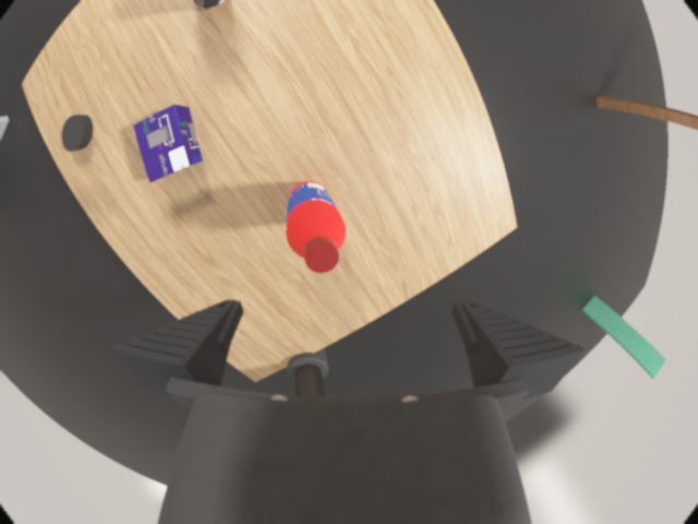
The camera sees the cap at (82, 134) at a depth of 22 centimetres.
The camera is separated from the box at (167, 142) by 26 centimetres.
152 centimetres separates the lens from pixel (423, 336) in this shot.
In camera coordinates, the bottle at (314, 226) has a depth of 24 centimetres.
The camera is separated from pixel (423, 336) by 152 centimetres.
